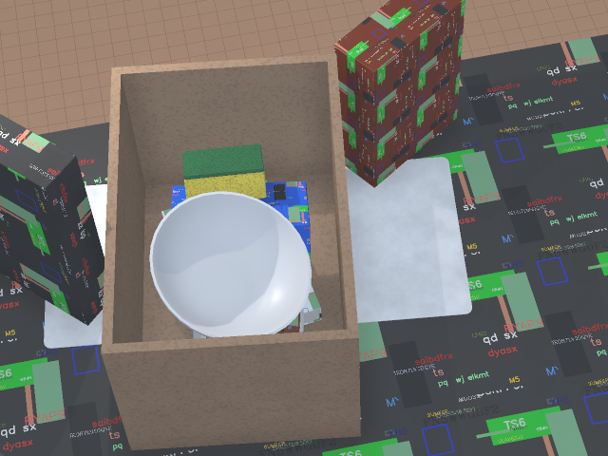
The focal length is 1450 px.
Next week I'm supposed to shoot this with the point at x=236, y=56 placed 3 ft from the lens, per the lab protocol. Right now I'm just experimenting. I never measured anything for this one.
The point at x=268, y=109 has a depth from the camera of 6 ft.
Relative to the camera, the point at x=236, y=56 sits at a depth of 10 ft.
